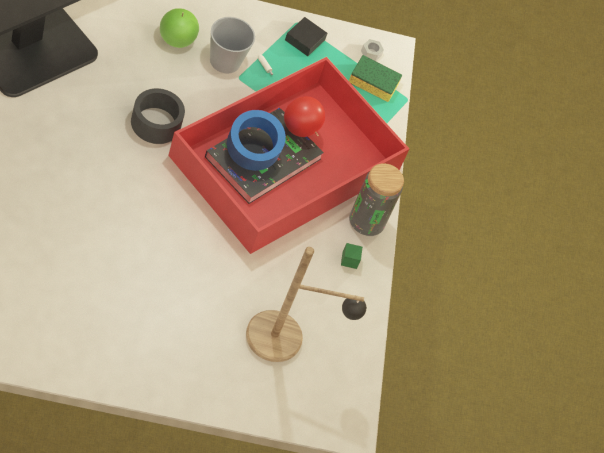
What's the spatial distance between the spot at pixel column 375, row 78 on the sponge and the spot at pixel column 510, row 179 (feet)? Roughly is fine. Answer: 3
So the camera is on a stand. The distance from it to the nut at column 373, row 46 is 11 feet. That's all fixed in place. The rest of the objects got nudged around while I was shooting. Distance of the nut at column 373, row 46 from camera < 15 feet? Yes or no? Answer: Yes.
